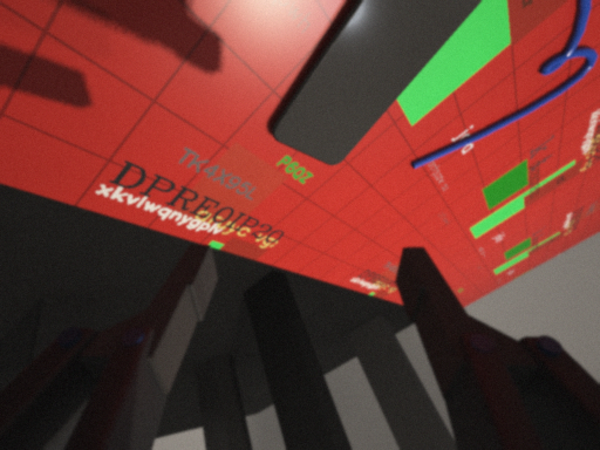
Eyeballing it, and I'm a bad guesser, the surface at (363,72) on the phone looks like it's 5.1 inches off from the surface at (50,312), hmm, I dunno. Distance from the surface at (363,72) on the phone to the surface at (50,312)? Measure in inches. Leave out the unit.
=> 58.6
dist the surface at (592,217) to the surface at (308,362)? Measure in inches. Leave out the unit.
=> 46.2
